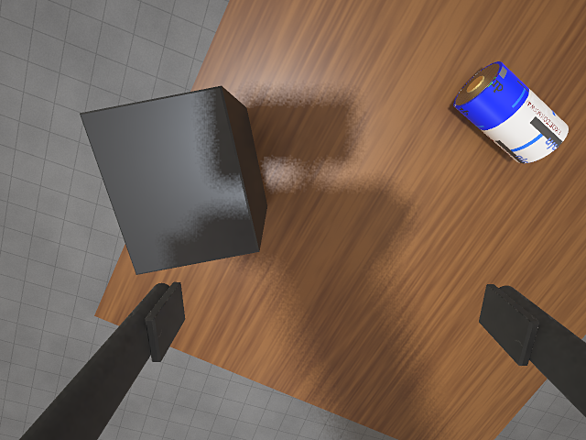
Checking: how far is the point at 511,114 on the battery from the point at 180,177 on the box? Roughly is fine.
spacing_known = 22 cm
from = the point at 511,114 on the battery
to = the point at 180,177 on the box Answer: 22 cm
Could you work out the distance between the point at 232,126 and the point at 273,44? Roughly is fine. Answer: 12 cm
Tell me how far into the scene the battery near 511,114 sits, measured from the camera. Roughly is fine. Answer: 21 cm
